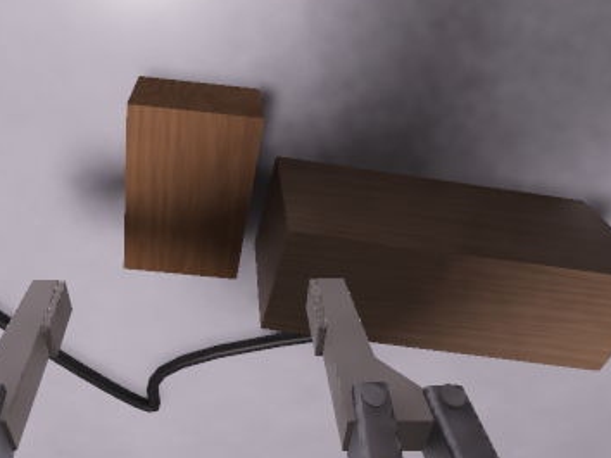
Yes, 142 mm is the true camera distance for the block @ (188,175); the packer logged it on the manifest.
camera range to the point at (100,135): 152 mm
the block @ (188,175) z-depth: 142 mm
